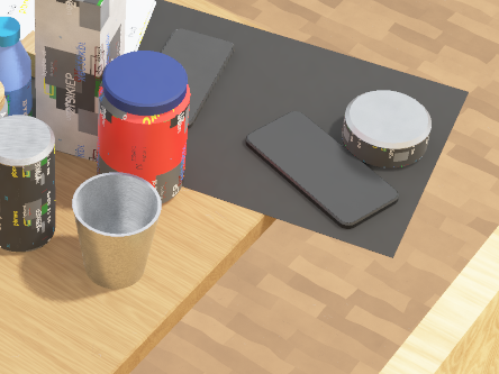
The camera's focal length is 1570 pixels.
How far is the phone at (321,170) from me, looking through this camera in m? 1.54
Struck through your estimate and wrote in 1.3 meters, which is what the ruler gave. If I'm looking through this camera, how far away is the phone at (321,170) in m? 1.3
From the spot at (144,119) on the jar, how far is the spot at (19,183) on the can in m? 0.11
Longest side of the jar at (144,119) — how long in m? 0.1
